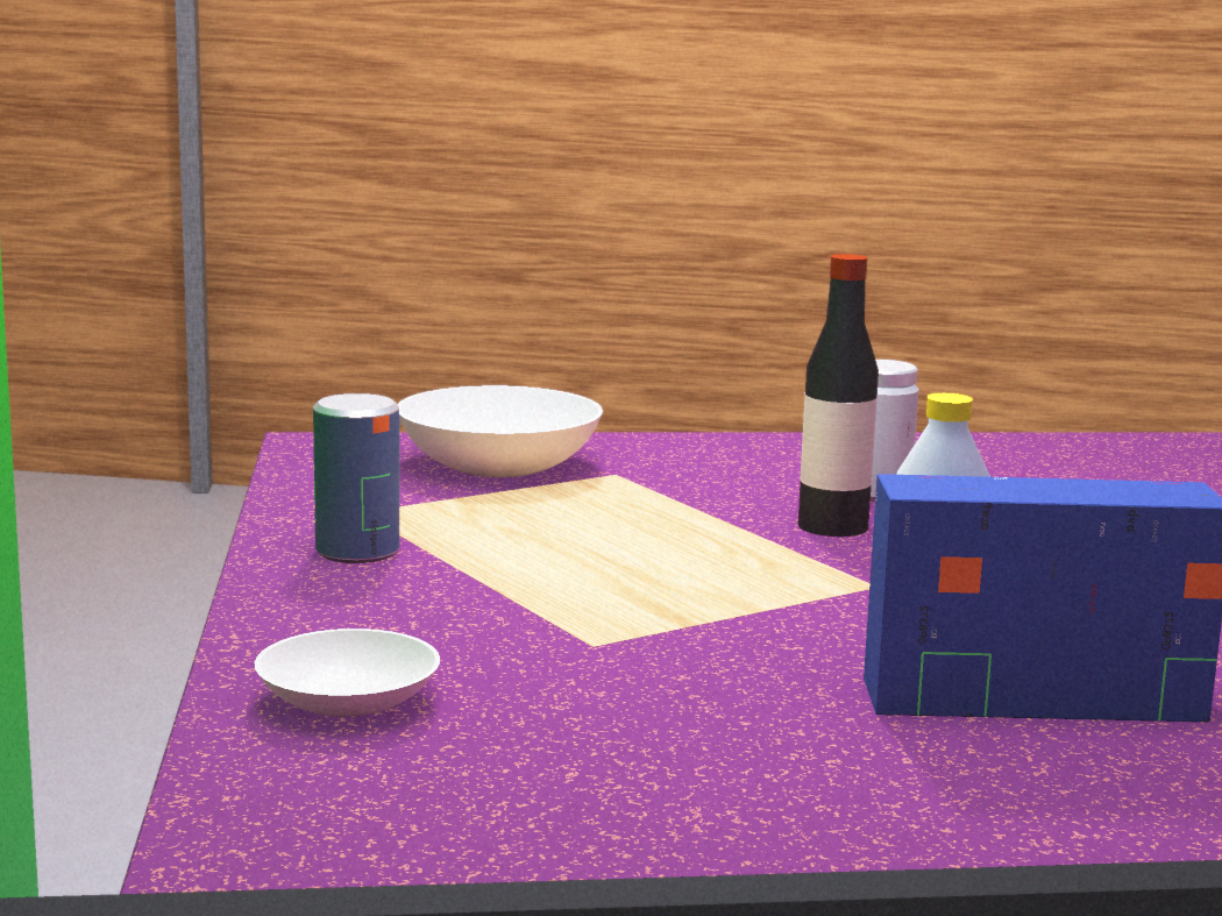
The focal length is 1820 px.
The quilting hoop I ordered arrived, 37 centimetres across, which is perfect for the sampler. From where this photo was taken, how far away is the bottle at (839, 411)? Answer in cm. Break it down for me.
Real size ≈ 5.8 cm
Edges: (806, 393), (876, 397)
Size in the image = √((876 − 806)² + (397 − 393)²) = 70 px
Depth = focal length × real size ÷ size in the image = 1820 × 5.8 ÷ 70 = 150.8 cm
